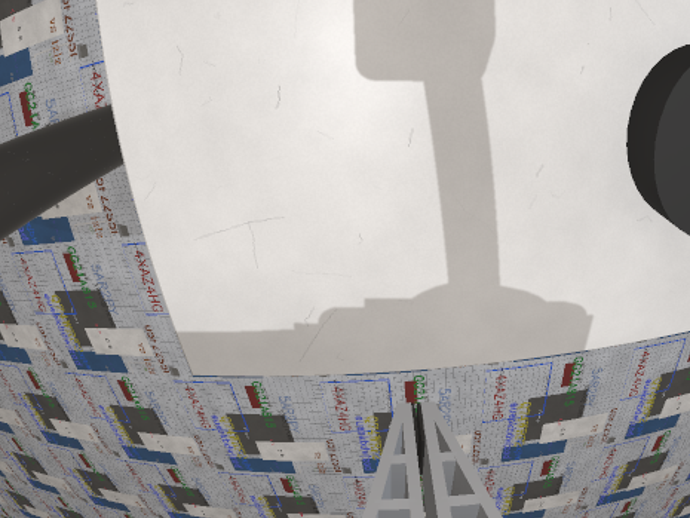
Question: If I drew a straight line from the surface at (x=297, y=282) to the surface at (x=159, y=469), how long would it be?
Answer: 1394 millimeters.

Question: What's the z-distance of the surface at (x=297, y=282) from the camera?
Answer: 166 millimeters.

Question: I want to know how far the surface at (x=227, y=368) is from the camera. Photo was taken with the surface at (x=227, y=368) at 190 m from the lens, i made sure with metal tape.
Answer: 190 m can't be right. It looks like about 190 millimeters.

